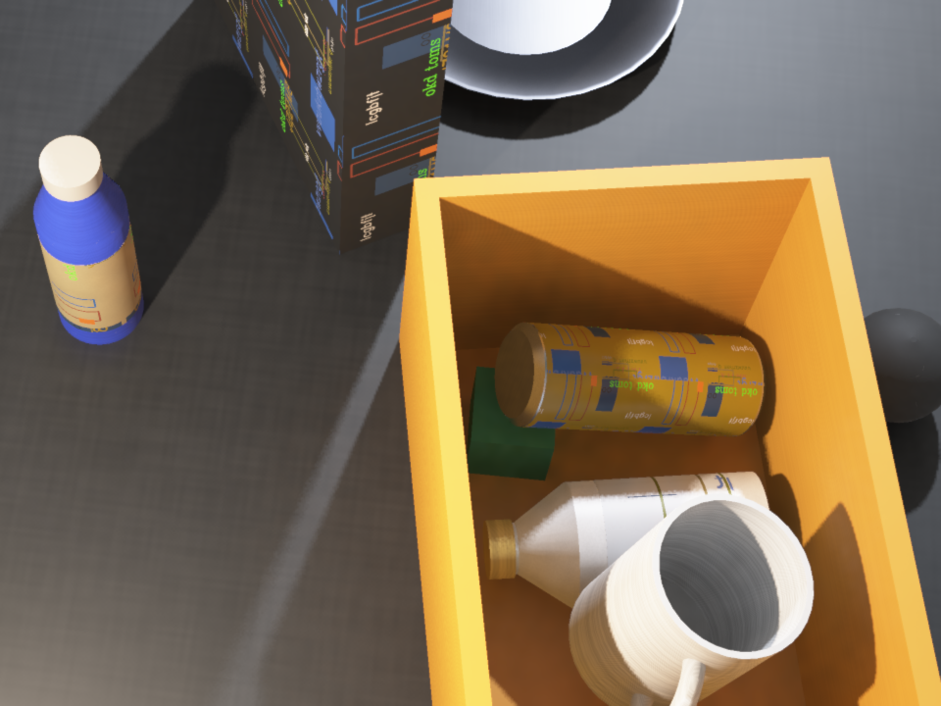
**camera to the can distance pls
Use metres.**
Approx. 0.945 m.

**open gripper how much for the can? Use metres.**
Approx. 0.052 m.

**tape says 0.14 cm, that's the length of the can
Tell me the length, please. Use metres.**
That 0.14 cm doesn't fit this picture. I'd estimate 0.141 m.

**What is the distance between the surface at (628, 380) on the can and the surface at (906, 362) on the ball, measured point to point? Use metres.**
Approx. 0.154 m.

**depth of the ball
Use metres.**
Approx. 0.979 m.

